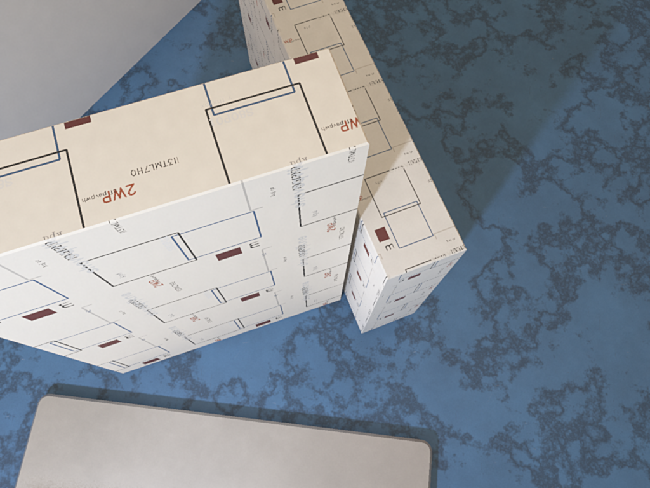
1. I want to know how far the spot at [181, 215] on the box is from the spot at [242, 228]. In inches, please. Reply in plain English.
Straight-line distance, the spot at [181, 215] on the box to the spot at [242, 228]: 1.6 inches.
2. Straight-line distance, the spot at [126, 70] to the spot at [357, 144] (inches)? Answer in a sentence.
The segment joining the spot at [126, 70] and the spot at [357, 144] has a length of 17.2 inches.
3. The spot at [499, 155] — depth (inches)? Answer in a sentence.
The range from the camera to the spot at [499, 155] is 21.9 inches.
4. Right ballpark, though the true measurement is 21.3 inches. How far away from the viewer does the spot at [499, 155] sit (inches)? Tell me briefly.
The spot at [499, 155] is at a depth of 21.3 inches.
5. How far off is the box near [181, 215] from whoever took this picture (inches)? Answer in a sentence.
The distance between the lens and the box near [181, 215] is 8.9 inches.
